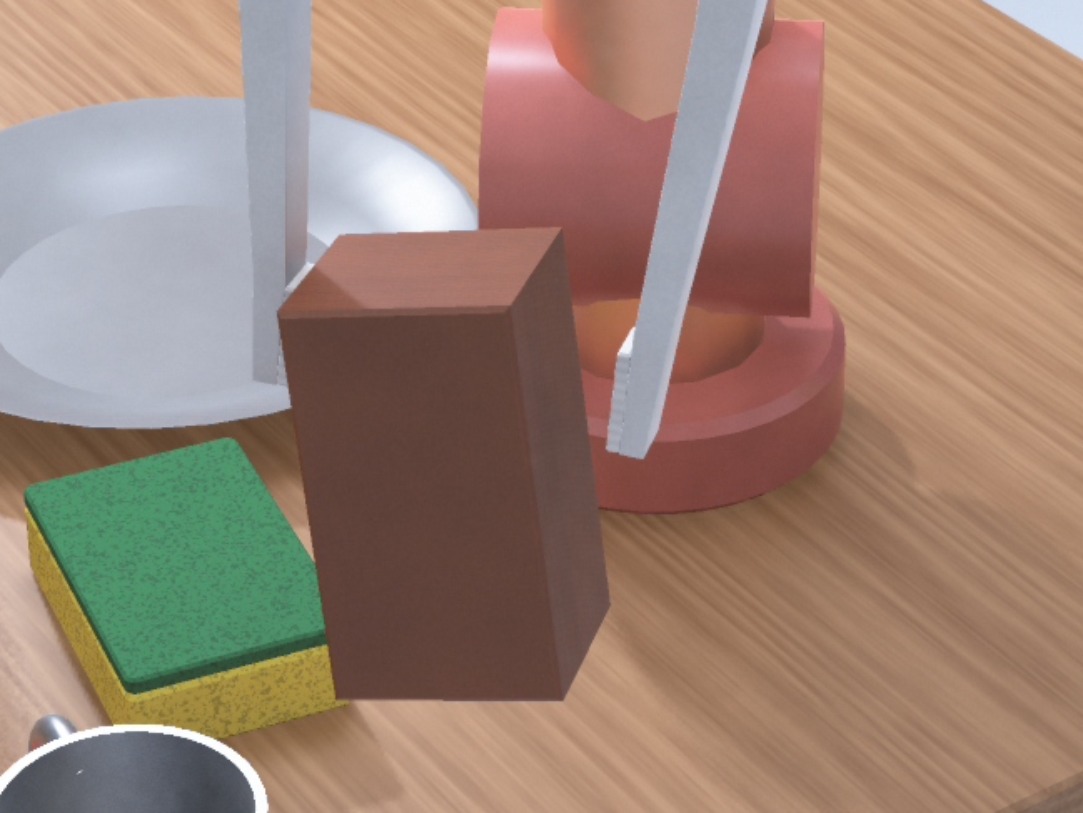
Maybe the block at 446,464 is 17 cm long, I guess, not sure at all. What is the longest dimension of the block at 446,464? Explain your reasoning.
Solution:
Distance from the camera ~ 67.4 cm
Endpoints: (414, 233), (474, 700)
Apparent span = sqrt((474 - 414)**2 + (700 - 233)**2) = 471 px
Focal length ~ 3740 px
Real span = distance from the camera * apparent span / focal length = 67.4 * 471 / 3740 = 8.5 cm
